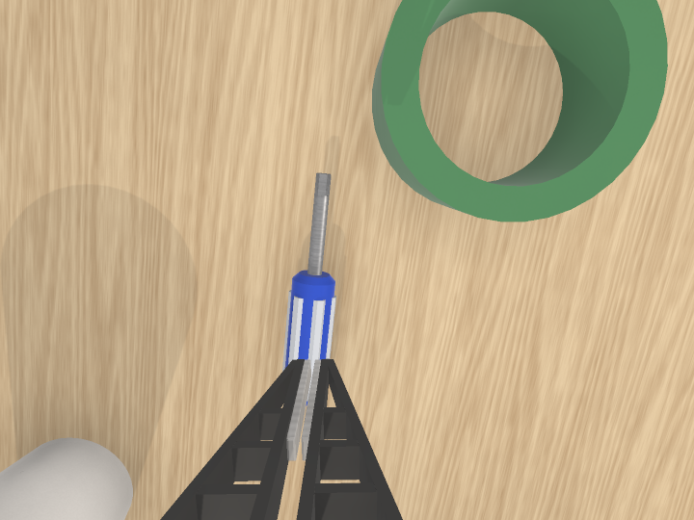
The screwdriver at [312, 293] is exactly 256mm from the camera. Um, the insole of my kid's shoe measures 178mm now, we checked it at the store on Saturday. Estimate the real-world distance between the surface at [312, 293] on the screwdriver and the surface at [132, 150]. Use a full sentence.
The vector from the surface at [312, 293] on the screwdriver to the surface at [132, 150] has a length of 141mm.
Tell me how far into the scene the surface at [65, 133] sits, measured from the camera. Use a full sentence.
Seen from the camera, the surface at [65, 133] lies at a depth of 262mm.
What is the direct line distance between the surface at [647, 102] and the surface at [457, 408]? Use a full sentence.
The straight-line distance between the surface at [647, 102] and the surface at [457, 408] is 214mm.
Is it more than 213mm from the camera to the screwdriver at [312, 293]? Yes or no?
yes
